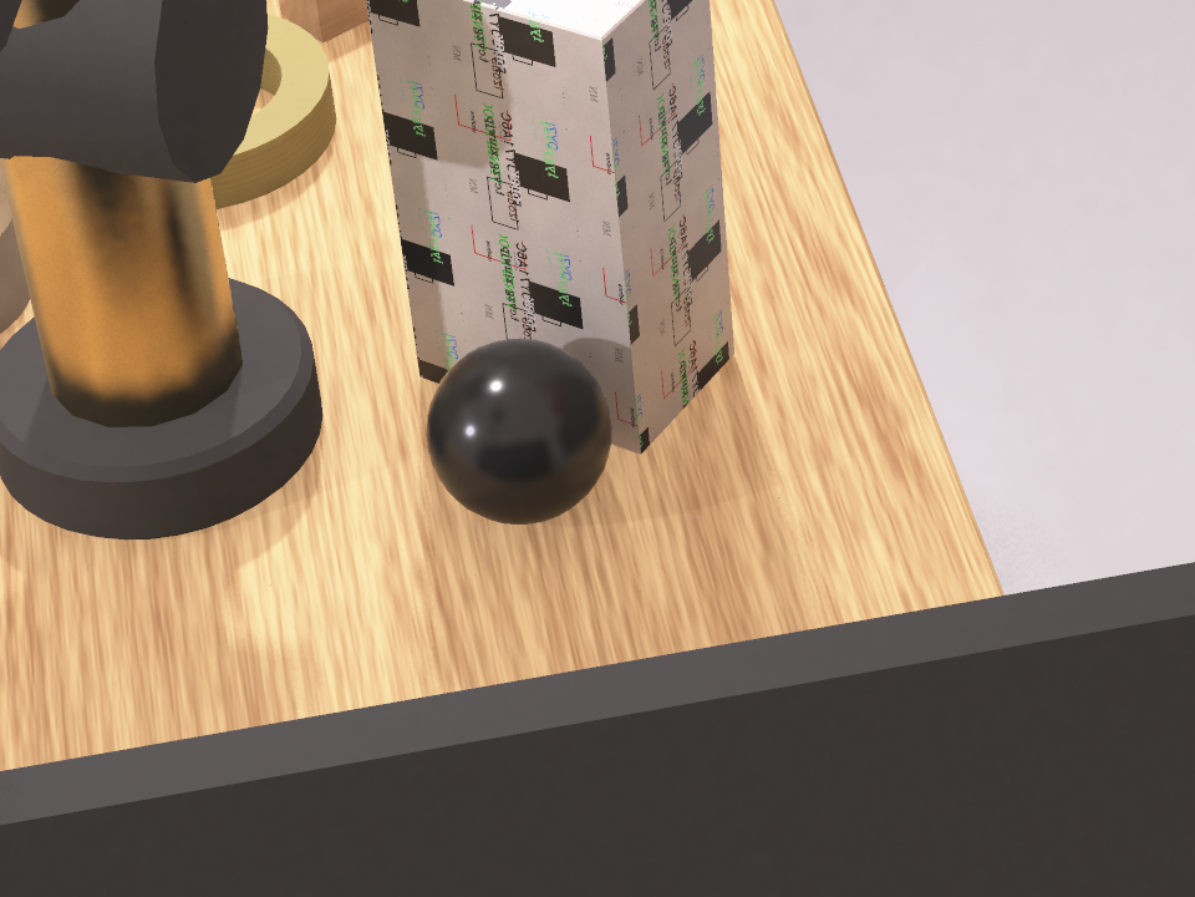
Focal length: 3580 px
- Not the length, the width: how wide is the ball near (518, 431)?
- 7 cm, roughly.
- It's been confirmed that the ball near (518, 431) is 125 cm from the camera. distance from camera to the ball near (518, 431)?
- The depth is 125 cm.
